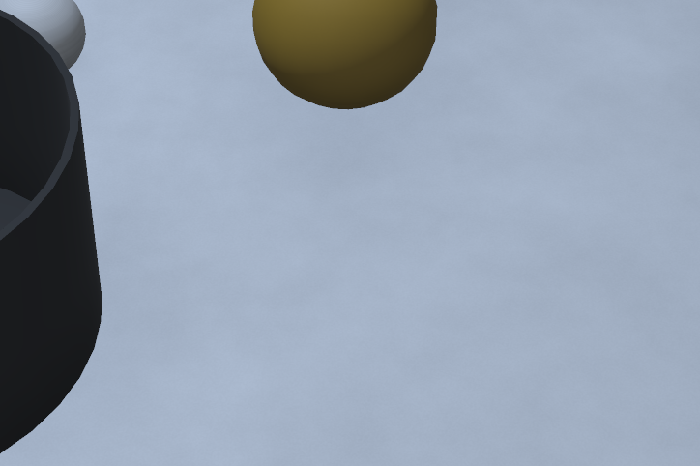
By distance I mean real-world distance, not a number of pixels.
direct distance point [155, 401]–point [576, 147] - 21.9 centimeters
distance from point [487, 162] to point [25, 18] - 20.7 centimeters
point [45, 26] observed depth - 67.3 centimeters
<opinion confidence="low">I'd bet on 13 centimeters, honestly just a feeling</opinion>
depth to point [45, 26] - 67.3 centimeters
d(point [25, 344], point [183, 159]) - 15.5 centimeters
